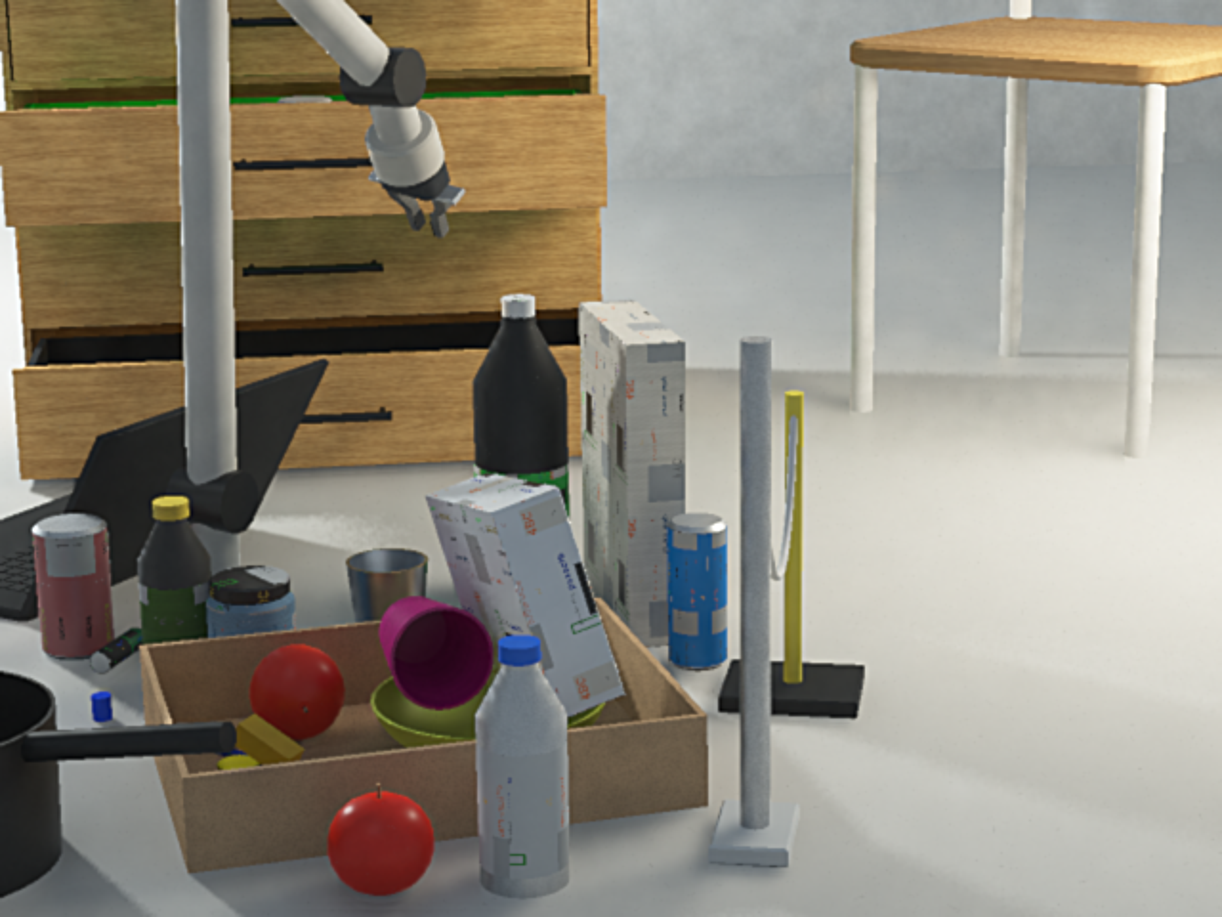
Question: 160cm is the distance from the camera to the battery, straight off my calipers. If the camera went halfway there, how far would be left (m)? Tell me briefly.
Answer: That would be 0.8 m.

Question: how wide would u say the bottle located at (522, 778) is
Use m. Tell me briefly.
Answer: 0.04 m

